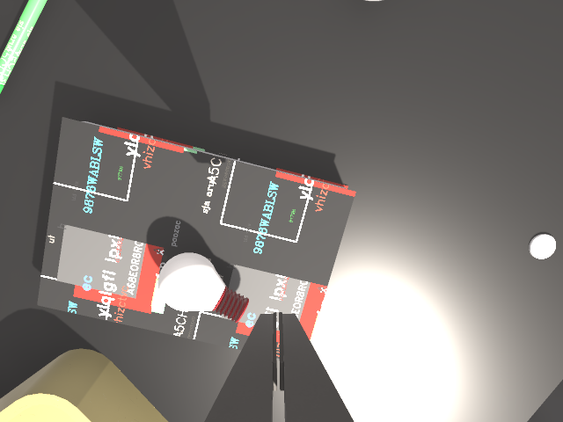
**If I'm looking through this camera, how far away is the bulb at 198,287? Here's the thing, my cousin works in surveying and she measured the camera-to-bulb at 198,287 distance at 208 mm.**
208 mm.

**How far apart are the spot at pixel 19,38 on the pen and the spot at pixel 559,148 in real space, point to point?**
358 mm.

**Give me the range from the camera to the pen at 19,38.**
227 mm.

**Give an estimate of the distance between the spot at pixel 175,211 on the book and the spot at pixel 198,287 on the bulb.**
53 mm.

